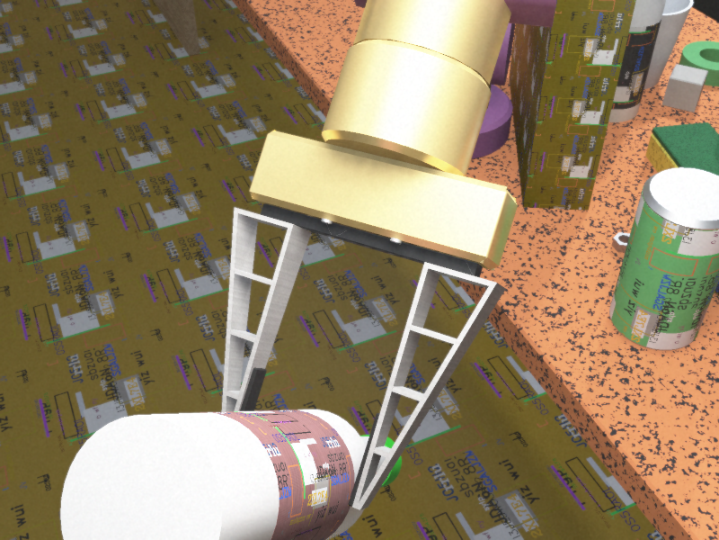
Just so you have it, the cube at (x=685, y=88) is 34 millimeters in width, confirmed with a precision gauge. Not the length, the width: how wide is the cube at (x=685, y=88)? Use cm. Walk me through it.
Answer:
Physical span ≈ 3.4 cm (from the question)
No estimate is needed, so the answer is 3.4 cm.
